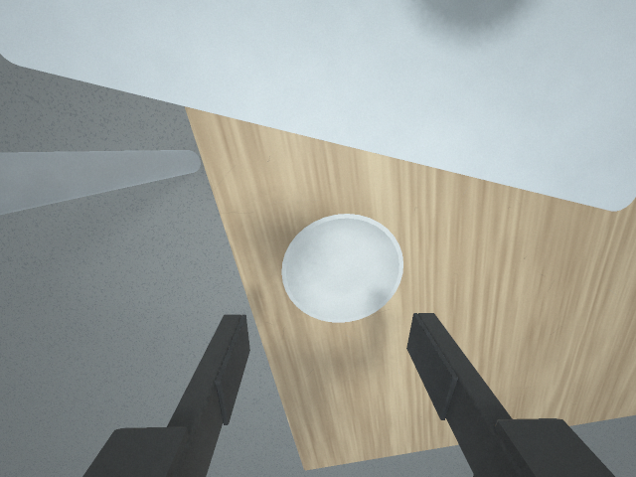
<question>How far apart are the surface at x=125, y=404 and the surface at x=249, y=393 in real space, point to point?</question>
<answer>75cm</answer>
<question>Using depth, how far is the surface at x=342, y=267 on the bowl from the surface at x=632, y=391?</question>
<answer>35.7cm</answer>
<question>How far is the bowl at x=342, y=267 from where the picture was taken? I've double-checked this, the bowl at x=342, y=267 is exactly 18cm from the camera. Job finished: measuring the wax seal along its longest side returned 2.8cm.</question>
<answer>18cm</answer>
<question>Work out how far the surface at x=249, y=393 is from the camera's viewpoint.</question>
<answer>146cm</answer>
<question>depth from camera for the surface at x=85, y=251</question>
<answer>109.2cm</answer>
